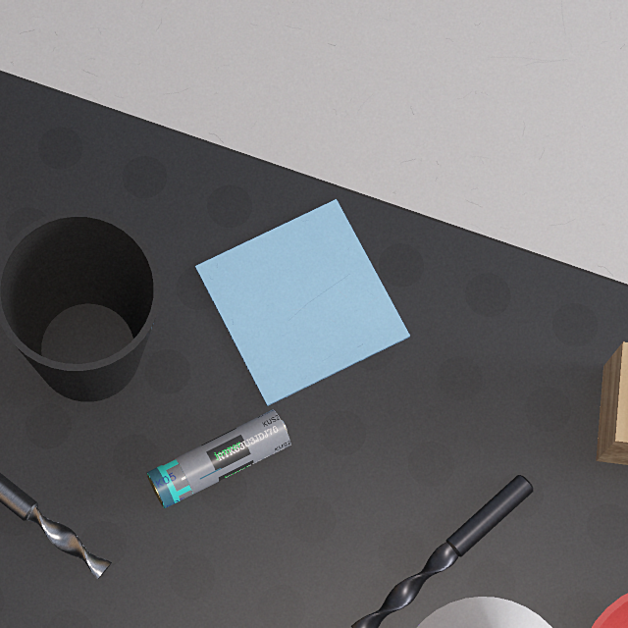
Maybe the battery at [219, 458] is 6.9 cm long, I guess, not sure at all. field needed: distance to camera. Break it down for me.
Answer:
Physical size ≈ 6.6 cm
Opposite edges: (154, 491), (284, 425)
Size in the image = √((284 - 154)² + (491 - 425)²) = 146 px
Focal length ≈ 2100 px
Distance from the camera = focal length × physical size / size in the image = 2100 × 6.6 / 146 = 94.9 cm
